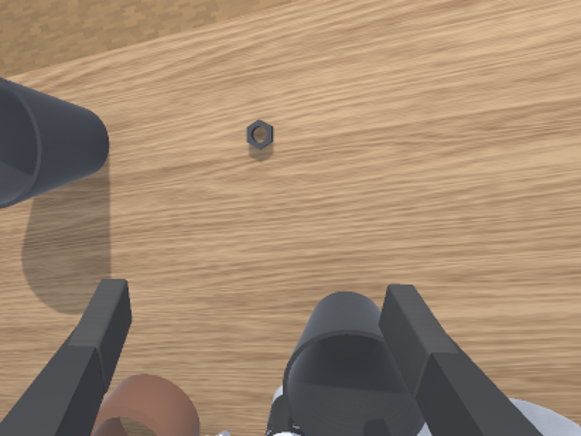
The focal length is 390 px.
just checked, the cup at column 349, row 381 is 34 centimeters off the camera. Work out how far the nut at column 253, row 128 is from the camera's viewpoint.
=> 33.1 centimeters
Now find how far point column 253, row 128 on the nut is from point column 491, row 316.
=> 25.4 centimeters
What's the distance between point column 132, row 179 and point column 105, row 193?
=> 3.4 centimeters
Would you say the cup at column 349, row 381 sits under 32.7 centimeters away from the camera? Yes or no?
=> No
